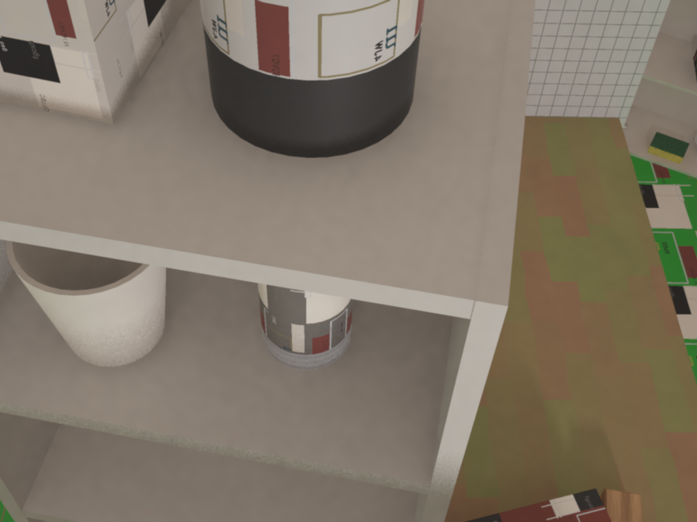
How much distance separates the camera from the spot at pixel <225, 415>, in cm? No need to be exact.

45 centimeters

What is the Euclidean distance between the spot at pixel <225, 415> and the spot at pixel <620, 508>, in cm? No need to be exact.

58 centimeters

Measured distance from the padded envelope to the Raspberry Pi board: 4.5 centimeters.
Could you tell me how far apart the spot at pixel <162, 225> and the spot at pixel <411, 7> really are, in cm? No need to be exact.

12 centimeters

